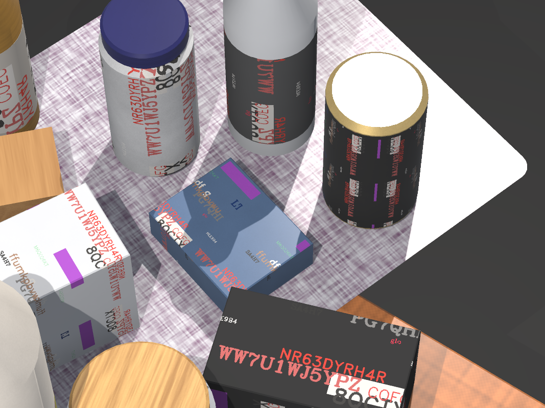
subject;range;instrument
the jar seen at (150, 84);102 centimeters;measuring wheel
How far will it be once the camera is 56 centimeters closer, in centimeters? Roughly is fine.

46 centimeters

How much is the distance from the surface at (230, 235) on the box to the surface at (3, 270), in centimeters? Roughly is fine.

14 centimeters

